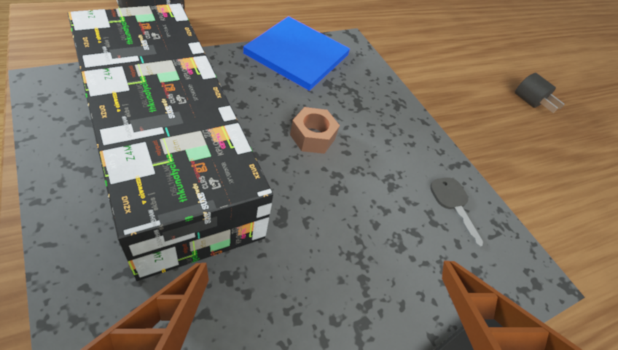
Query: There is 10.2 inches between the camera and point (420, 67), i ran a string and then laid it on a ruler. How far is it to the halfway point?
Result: 5.1 inches
